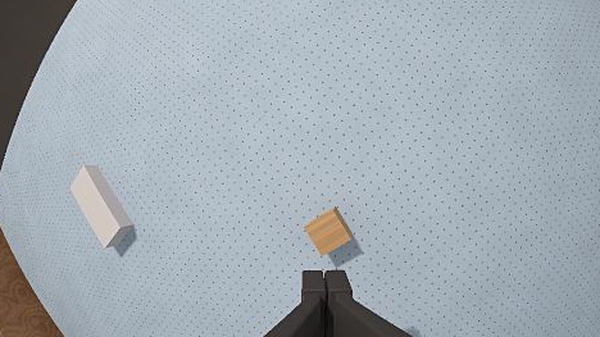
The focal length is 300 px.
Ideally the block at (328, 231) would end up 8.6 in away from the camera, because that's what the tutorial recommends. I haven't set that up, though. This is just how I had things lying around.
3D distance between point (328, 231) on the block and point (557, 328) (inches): 12.1
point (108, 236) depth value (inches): 12
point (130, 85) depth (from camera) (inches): 12.8
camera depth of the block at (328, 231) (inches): 9.9
